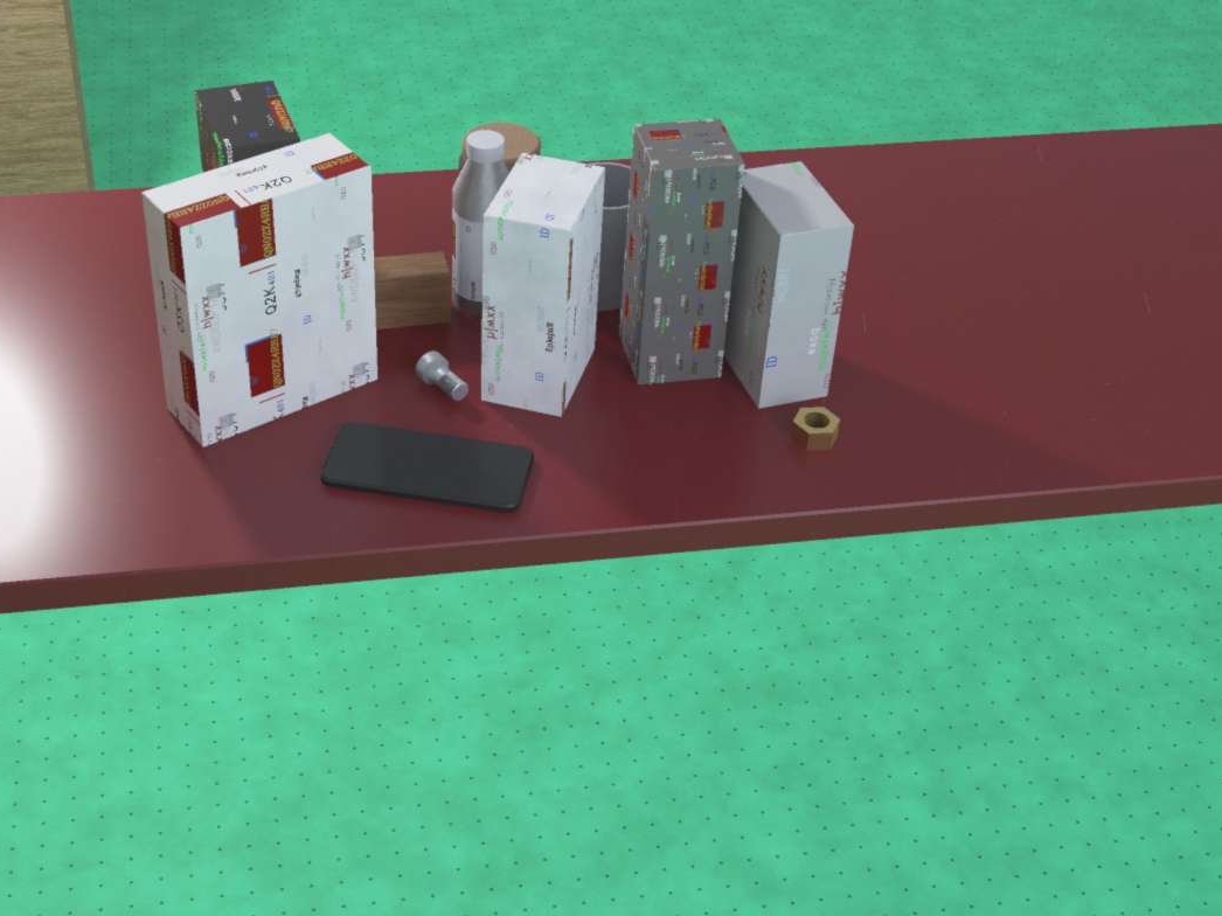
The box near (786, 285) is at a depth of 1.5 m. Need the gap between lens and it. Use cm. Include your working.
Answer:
Depth ≈ 150.0 cm (given)
No estimate is needed, so the answer is 150.0 cm.
